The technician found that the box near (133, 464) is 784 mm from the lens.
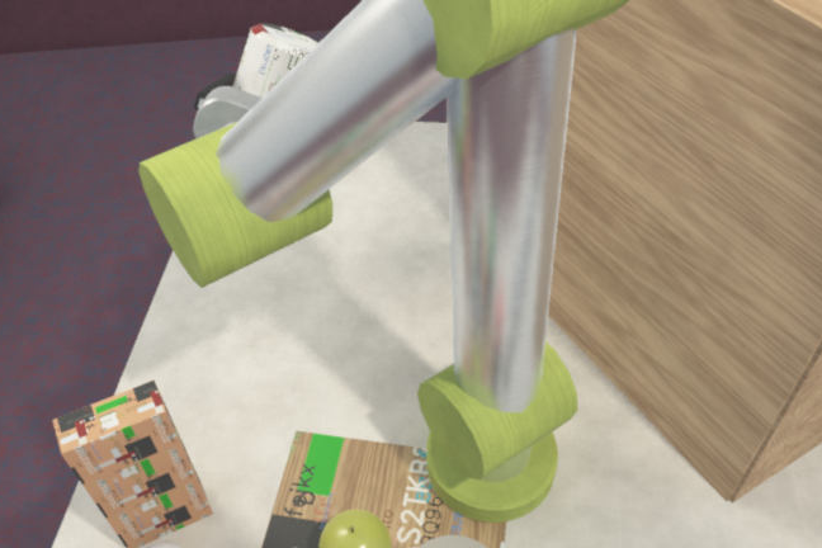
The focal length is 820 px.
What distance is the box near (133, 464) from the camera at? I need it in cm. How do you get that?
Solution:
Depth: about 78.4 cm (your figure)
Answer: 78.4 cm
